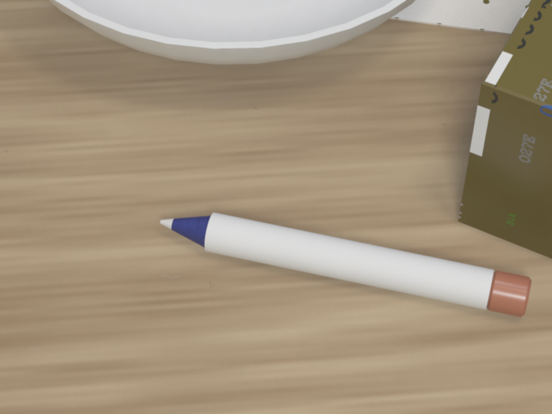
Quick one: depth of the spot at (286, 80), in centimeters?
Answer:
53.9 centimetres or so.
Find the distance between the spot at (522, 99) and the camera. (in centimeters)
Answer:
43.7 centimetres or so.
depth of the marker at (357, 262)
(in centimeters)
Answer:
47.1 centimetres, roughly.
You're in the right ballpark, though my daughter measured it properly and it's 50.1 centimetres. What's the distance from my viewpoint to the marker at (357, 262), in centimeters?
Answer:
50.1 centimetres, as you mentioned.
